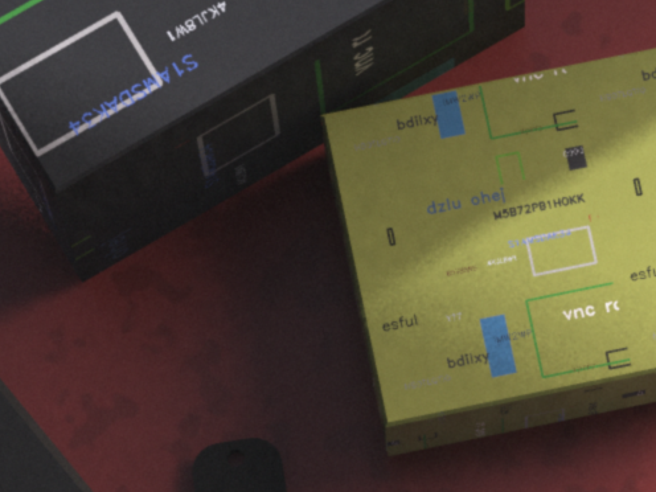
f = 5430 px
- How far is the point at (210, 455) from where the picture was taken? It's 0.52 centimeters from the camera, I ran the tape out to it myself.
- Roughly 121.1 centimeters. The 0.52 centimeters figure must have the wrong number or unit.
